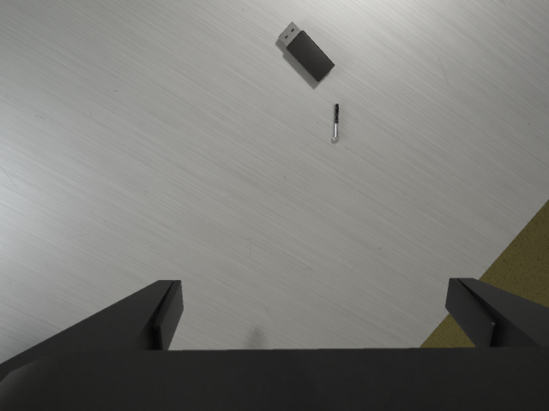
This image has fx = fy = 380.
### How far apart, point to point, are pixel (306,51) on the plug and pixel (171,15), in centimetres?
9.8

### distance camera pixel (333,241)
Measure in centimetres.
31.8

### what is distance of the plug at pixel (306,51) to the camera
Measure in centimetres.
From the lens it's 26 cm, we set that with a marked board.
26

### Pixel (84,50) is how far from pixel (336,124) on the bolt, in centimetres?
18.8

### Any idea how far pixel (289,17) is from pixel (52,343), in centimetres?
25.3

